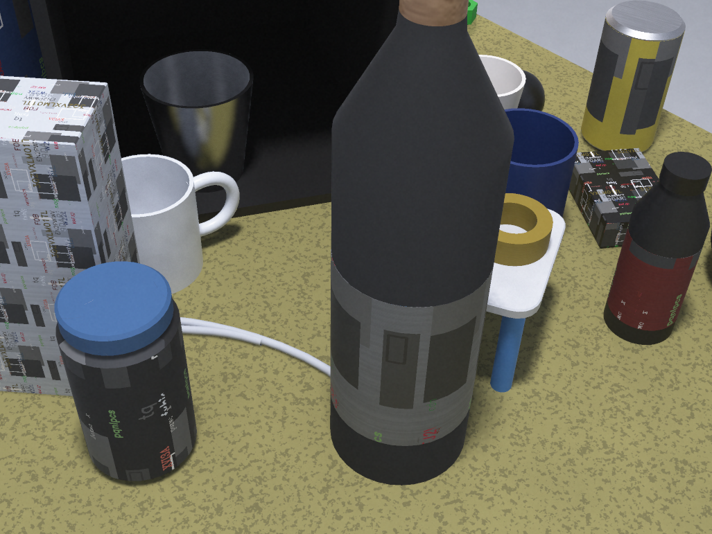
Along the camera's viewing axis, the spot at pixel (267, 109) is 86.5 cm out.
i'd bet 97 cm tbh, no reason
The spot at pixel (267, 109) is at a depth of 86.5 cm.
